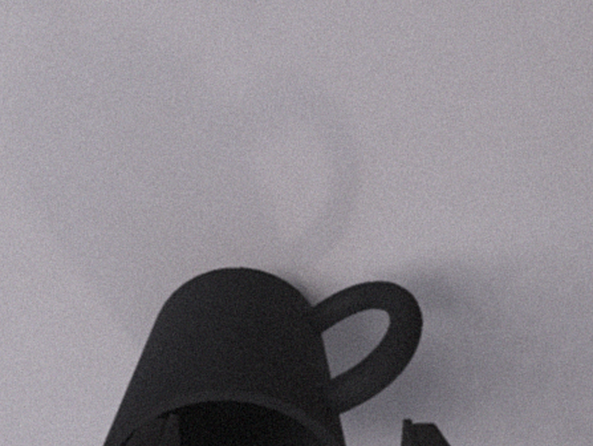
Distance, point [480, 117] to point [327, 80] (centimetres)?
6 cm
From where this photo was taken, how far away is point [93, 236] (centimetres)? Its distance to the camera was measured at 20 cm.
20 cm
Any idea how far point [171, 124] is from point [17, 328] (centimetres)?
10 cm
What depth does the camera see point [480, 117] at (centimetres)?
20 cm
